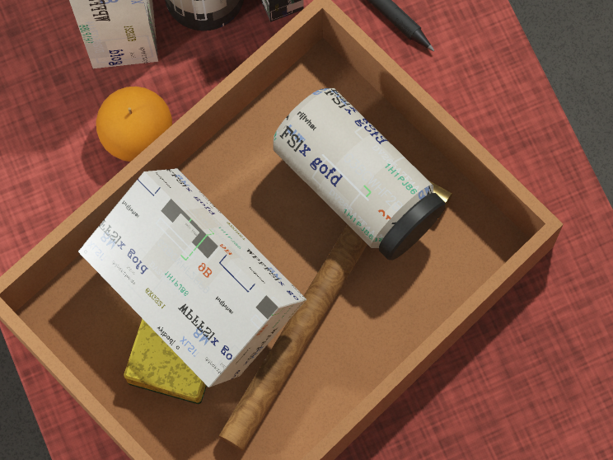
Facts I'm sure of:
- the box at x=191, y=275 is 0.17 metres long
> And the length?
0.17 metres.
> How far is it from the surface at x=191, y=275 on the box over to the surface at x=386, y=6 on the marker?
Around 0.34 metres.
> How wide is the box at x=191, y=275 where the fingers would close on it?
Around 0.11 metres.
